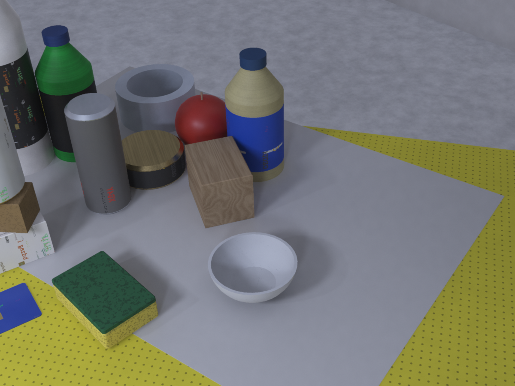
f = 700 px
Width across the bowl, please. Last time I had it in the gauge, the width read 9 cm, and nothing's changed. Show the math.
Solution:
Actual size = 9.0 cm, as given
So the width is 9.0 cm.
